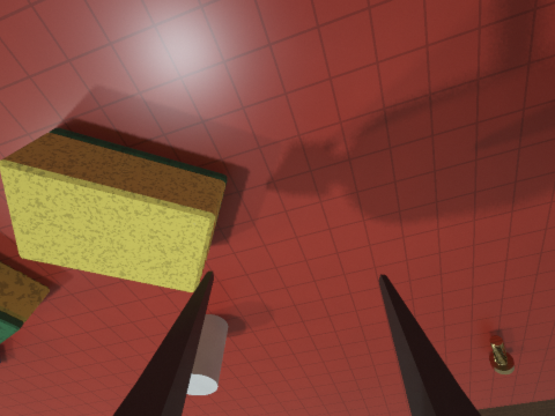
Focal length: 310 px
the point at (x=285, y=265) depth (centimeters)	22
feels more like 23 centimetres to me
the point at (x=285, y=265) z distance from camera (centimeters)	22
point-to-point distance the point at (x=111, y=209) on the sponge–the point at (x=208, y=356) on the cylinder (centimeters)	14
